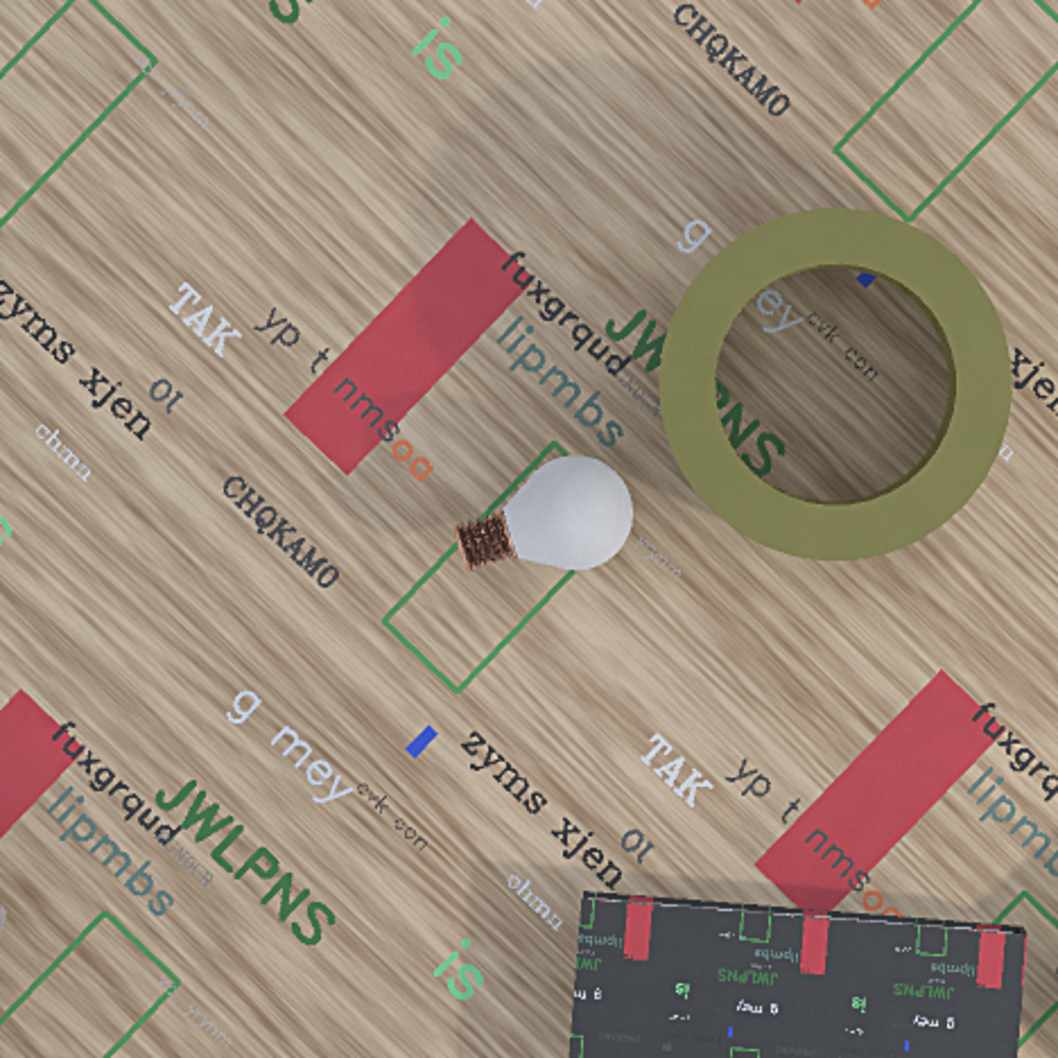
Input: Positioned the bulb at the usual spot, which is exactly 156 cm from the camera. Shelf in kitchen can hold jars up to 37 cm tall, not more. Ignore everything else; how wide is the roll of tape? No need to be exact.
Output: 12 cm
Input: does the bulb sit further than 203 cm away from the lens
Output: no
